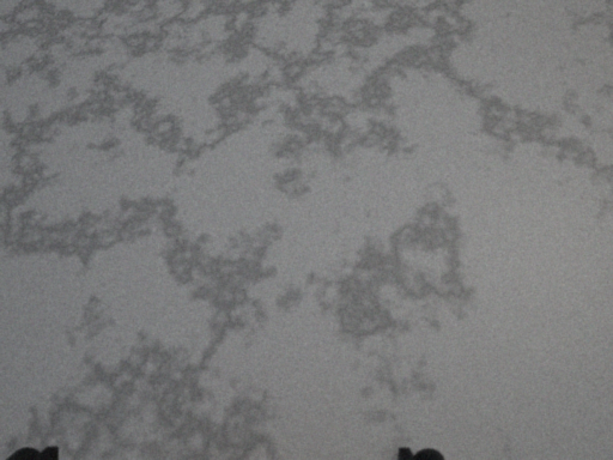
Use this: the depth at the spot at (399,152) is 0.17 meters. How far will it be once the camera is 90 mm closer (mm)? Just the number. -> 80
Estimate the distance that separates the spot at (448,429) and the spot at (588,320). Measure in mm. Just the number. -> 51
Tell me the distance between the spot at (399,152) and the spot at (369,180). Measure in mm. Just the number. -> 15
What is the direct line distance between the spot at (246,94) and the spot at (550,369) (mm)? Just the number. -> 144
